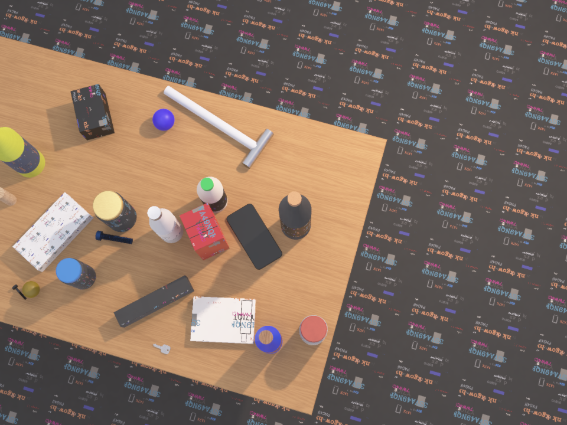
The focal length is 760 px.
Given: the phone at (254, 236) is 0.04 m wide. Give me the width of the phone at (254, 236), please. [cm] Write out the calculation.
Real size: about 4.0 cm (as stated)
Answer: 4.0 cm
